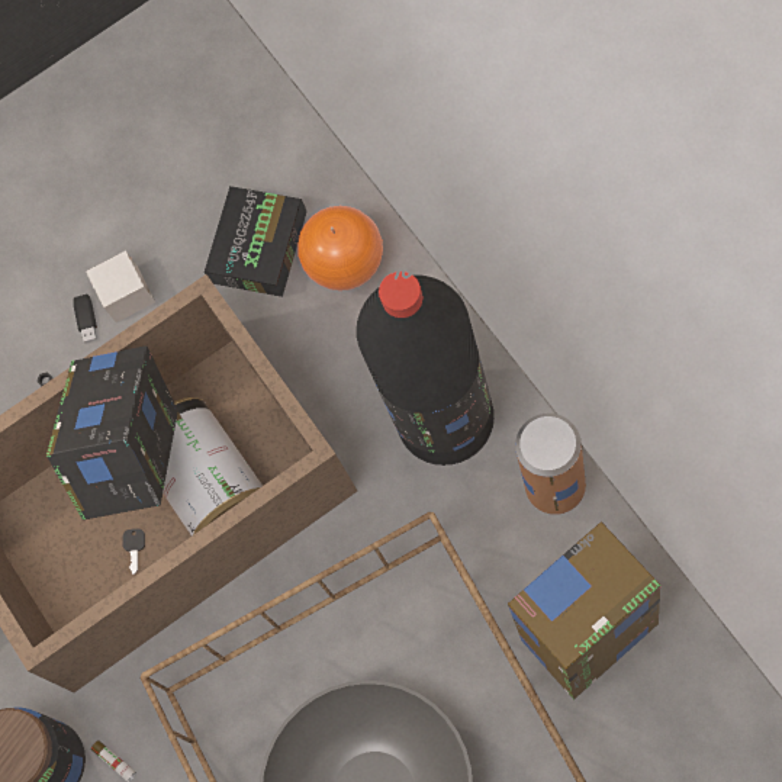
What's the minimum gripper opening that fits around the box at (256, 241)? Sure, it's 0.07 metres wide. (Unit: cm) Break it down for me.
Real span = 7.0 cm (given)
There's nothing to calculate: the width is 7.0 cm.
